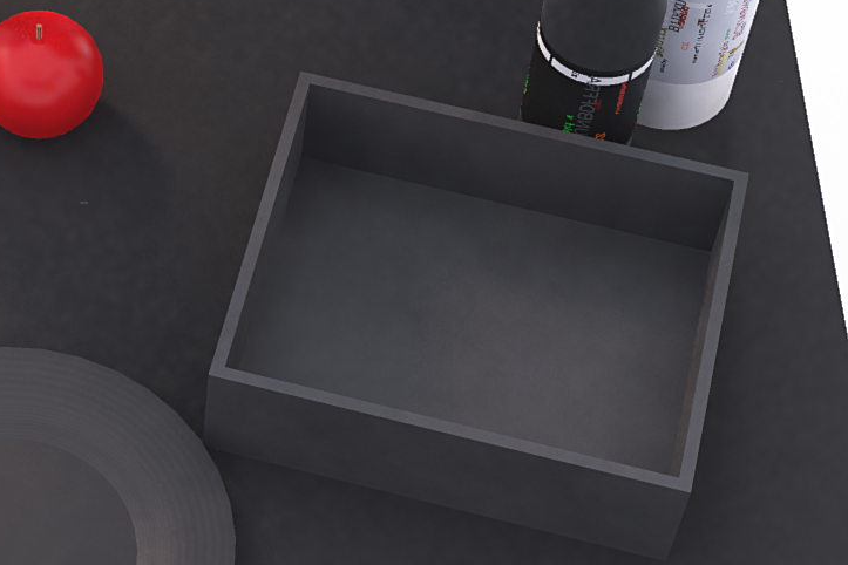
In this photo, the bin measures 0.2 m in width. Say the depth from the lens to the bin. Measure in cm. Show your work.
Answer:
Real size = 20.0 cm (your figure)
Edges: (246, 253), (712, 368)
Apparent size = √((712 − 246)² + (368 − 253)²) = 480 px
Focal length ≈ 2930 px
Distance = focal length × real size / apparent size = 2930 × 20.0 / 480 = 122.1 cm
